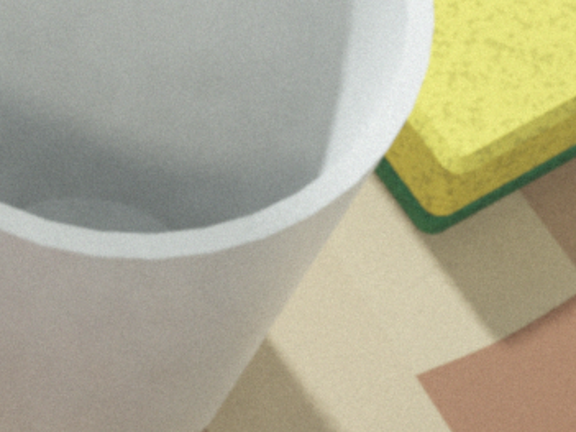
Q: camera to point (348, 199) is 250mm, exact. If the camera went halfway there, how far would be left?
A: That comes to 125mm.
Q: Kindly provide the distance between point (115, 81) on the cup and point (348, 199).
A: 80mm
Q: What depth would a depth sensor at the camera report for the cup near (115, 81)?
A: The depth is 320mm.
